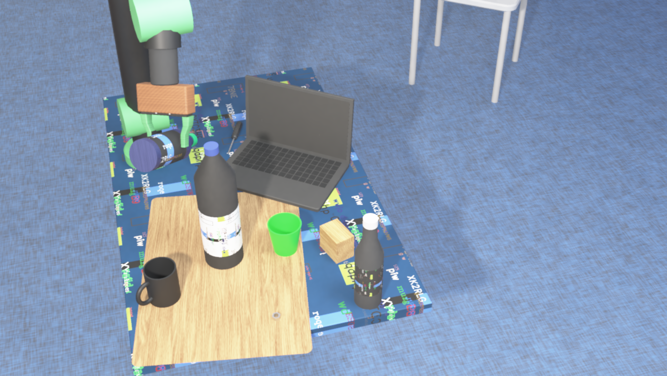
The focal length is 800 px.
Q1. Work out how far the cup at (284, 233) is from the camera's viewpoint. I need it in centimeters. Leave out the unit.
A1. 186

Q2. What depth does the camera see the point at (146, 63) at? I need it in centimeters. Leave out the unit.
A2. 190

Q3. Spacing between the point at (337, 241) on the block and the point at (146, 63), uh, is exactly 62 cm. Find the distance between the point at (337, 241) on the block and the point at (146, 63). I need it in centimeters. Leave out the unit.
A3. 62

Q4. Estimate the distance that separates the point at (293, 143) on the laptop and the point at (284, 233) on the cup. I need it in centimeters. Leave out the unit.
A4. 34

